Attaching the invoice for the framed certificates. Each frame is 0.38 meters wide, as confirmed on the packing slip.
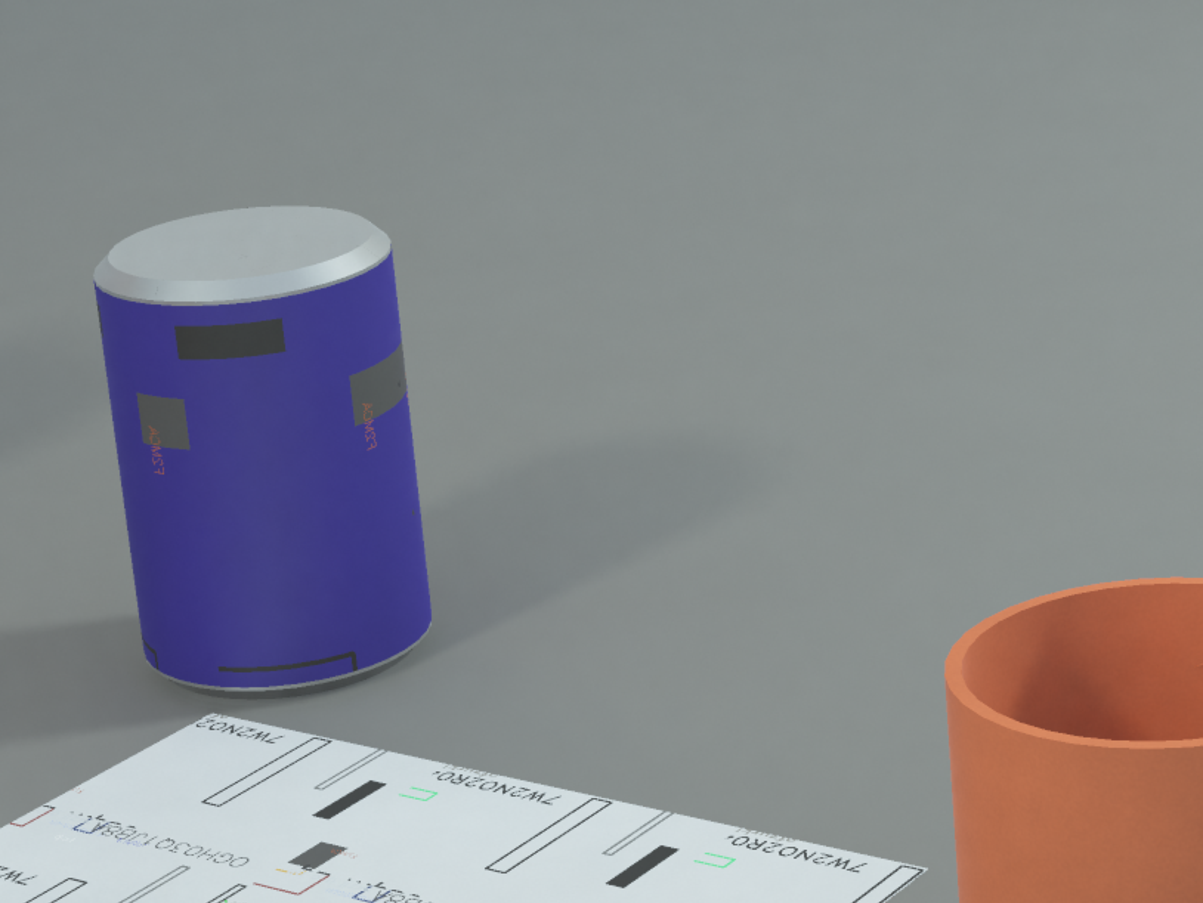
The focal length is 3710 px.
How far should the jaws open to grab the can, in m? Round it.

roughly 0.07 meters

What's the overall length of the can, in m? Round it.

roughly 0.12 meters

